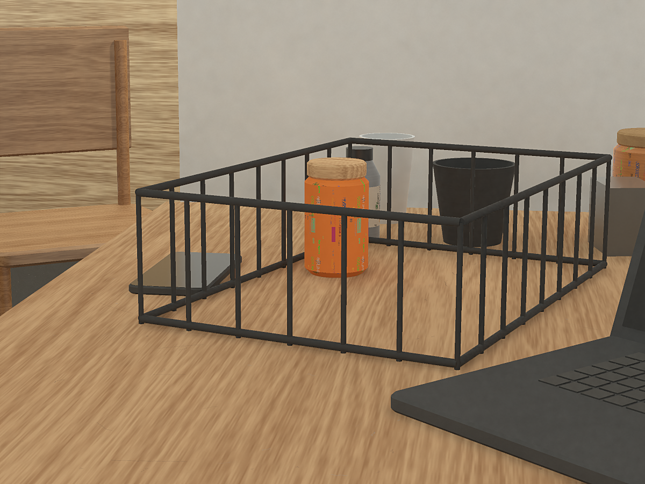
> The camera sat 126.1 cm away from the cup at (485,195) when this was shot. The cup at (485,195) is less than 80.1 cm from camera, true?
no
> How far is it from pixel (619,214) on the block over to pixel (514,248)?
10.2 cm
